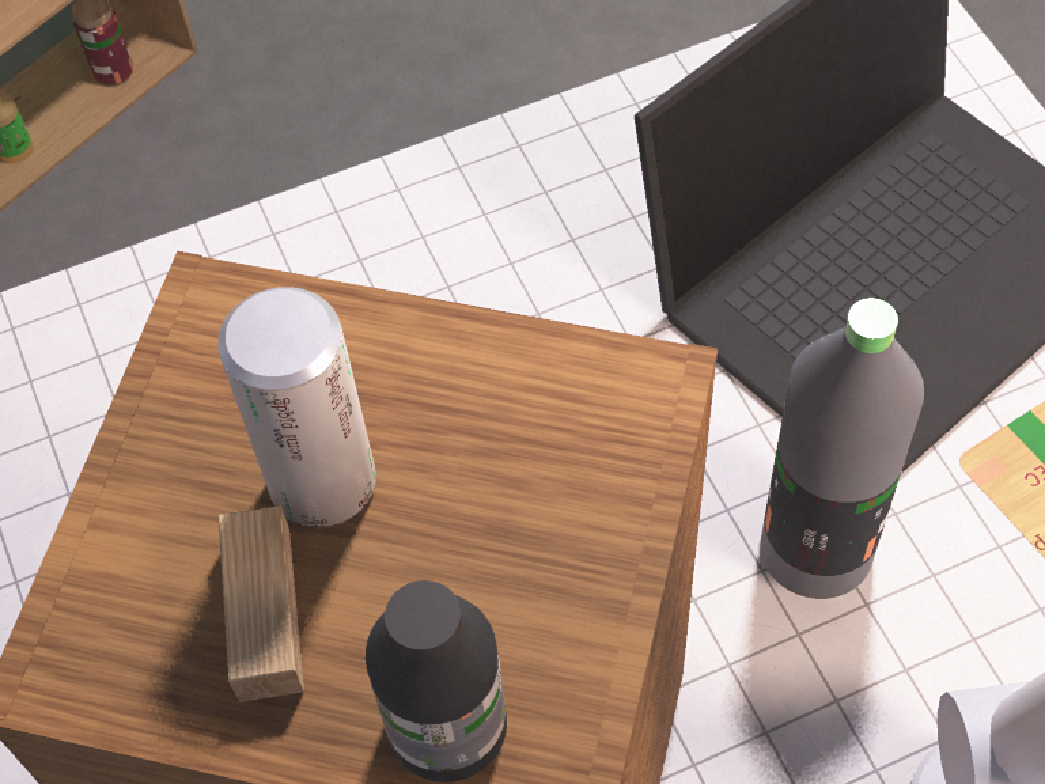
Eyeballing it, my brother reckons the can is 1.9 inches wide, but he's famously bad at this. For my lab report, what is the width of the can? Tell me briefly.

2 inches, roughly.

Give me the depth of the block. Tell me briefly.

Maybe 30.1 inches.

